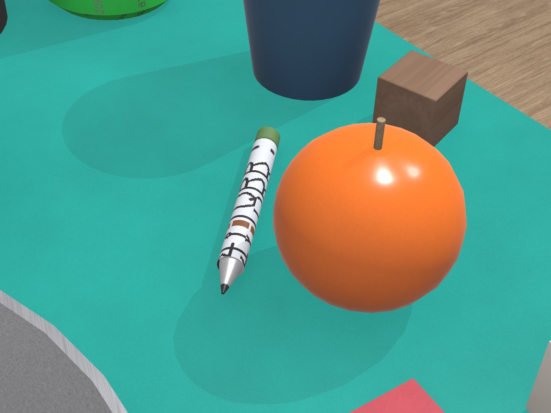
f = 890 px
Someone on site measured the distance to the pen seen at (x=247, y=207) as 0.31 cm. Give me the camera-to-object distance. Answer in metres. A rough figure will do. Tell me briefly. I think there's been a mix-up: it looks like 0.31 m, not 0.31 cm.
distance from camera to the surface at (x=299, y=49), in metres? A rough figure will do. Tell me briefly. Estimated at 0.36 m.
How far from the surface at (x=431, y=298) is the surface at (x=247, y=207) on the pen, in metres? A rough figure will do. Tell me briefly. Close to 0.07 m.
